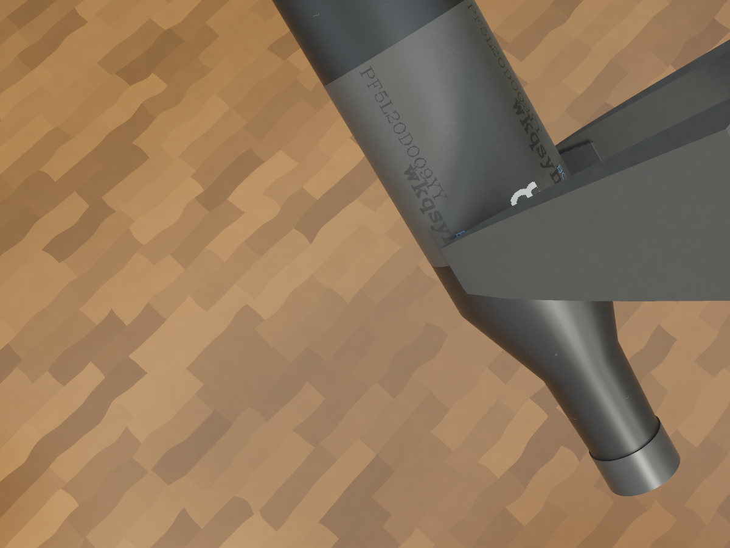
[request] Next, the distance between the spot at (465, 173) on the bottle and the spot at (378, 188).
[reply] 1277 mm
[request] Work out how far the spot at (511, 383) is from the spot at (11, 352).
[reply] 789 mm
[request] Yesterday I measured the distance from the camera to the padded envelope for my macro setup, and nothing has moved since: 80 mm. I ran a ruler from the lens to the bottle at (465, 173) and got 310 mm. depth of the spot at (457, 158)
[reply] 309 mm
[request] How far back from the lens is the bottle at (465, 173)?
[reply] 310 mm
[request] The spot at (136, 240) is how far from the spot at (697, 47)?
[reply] 1044 mm
